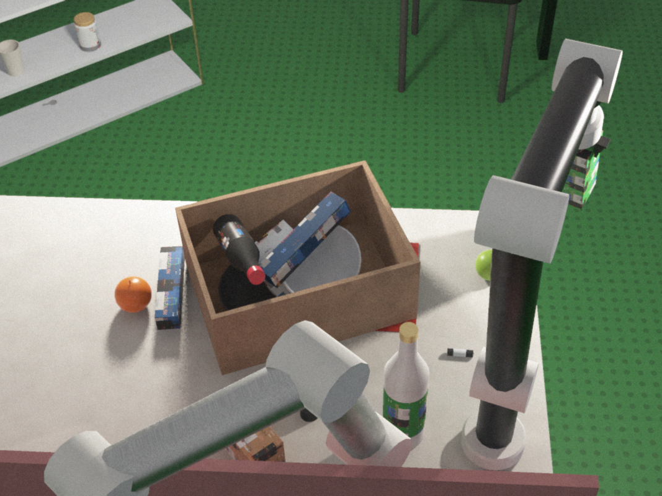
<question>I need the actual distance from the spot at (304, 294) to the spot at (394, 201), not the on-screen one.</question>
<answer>1591 millimetres</answer>
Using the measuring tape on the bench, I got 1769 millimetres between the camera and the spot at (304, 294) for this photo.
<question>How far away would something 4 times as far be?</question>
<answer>7076 millimetres</answer>
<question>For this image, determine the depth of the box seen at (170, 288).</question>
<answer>1959 millimetres</answer>
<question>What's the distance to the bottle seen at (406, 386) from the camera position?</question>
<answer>1598 millimetres</answer>
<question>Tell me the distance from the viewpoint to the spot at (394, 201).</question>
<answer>3319 millimetres</answer>
